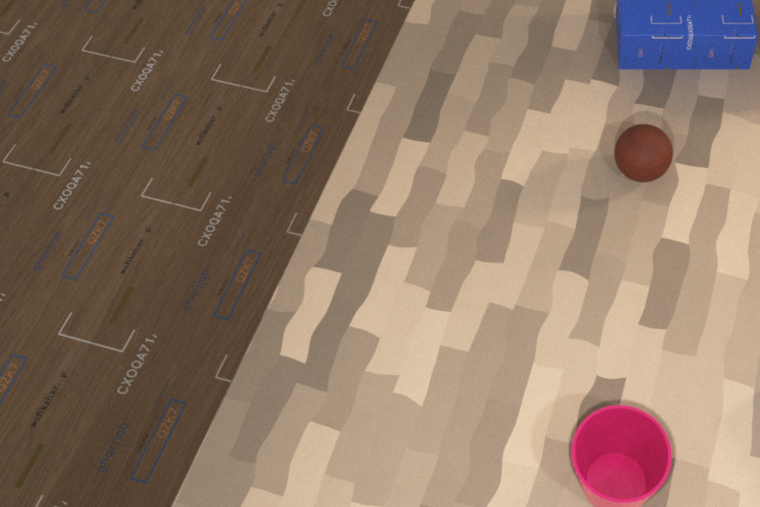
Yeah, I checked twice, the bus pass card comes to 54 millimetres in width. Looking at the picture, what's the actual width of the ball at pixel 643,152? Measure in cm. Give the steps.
Distance ≈ 114.5 cm
Edge pixels: (623, 173), (664, 132)
Span in the image = sqrt((664 - 623)^2 + (173 - 132)^2) = 58 px
Focal length ≈ 1020 px
Actual span = distance * span in the image / focal length = 114.5 * 58 / 1020 = 6.5 cm
